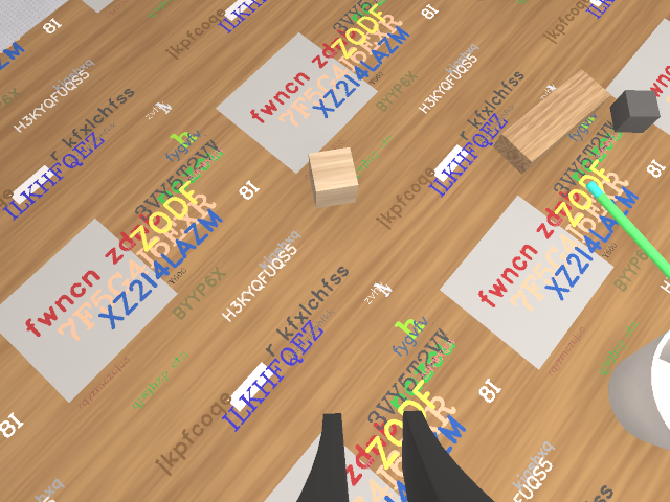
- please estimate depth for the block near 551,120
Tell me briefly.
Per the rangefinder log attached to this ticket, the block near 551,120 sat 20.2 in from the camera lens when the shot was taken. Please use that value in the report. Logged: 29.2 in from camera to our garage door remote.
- The camera sees the block near 551,120 at a depth of 20.2 in.
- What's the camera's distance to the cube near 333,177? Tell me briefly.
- Relative to the camera, the cube near 333,177 sits at a depth of 18.7 in.
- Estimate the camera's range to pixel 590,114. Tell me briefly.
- Measured from the camera, pixel 590,114 is 21.1 in away.
